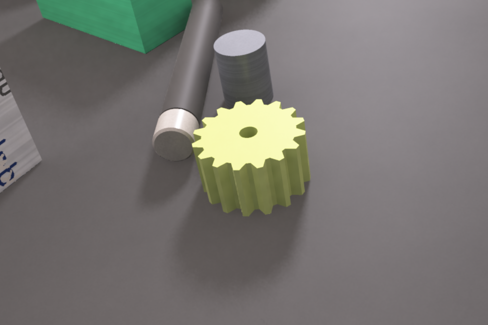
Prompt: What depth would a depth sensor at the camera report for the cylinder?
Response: 26.3 centimeters

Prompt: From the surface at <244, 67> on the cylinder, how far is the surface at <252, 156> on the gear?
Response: 6 centimeters

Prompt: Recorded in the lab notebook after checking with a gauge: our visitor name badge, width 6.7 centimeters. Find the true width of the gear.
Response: 4.1 centimeters

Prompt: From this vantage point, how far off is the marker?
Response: 27.2 centimeters

